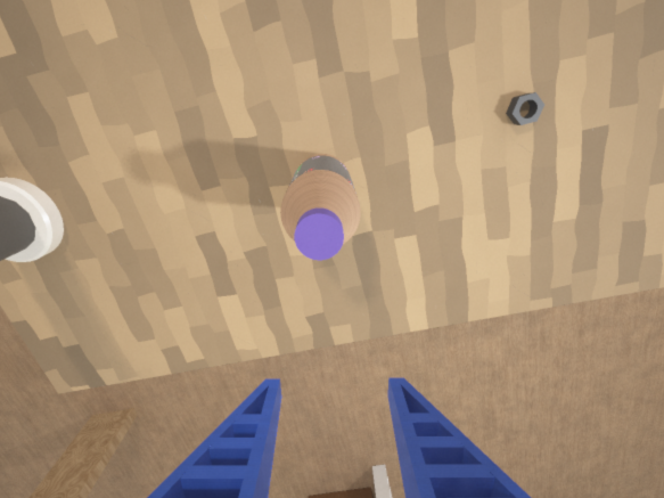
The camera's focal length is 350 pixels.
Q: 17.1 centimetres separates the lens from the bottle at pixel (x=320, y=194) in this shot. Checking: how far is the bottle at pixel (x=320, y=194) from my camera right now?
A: The camera is 17.1 centimetres from the bottle at pixel (x=320, y=194).
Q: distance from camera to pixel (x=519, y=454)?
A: That's 134 centimetres.
